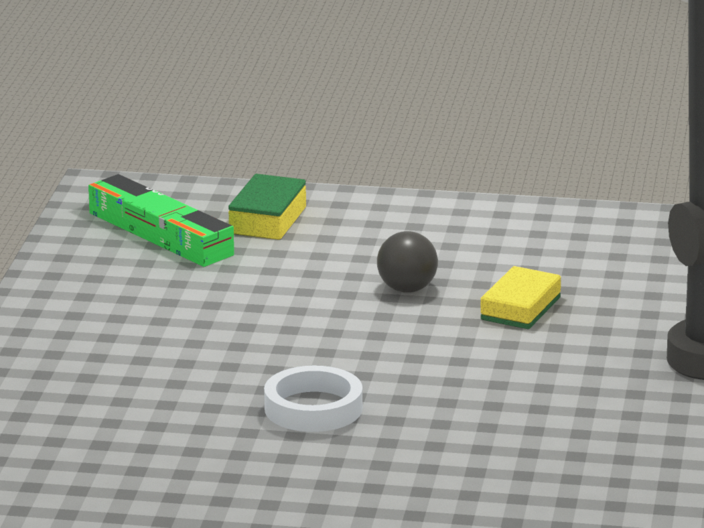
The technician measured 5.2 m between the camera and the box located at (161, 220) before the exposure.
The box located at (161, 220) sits 5.2 m from the camera.
